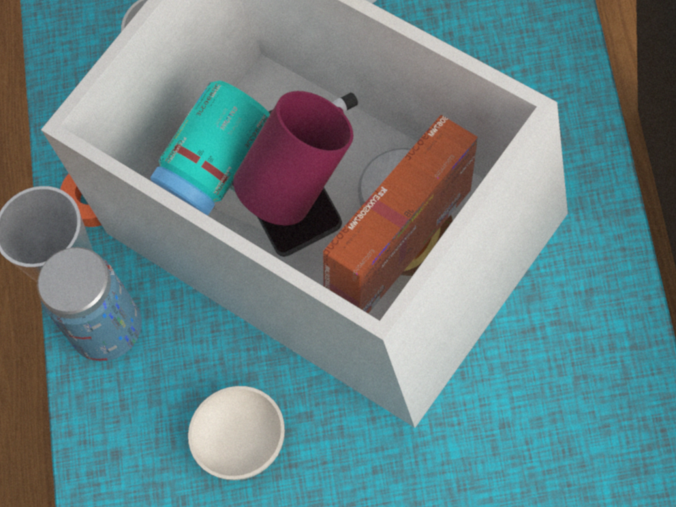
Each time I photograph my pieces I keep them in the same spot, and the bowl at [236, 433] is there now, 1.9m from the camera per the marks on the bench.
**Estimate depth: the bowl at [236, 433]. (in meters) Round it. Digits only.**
1.9

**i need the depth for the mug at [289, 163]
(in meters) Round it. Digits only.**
1.8

